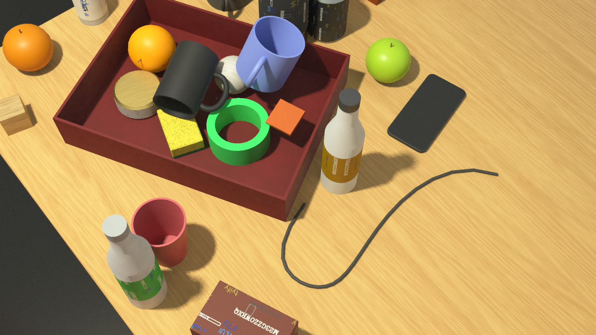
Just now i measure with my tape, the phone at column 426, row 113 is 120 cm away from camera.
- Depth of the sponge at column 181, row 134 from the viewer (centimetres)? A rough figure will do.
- 114 cm
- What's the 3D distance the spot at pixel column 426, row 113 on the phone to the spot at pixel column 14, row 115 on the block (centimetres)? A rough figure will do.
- 70 cm
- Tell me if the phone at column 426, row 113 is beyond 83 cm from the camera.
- yes
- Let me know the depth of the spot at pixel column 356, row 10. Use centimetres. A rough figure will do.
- 133 cm
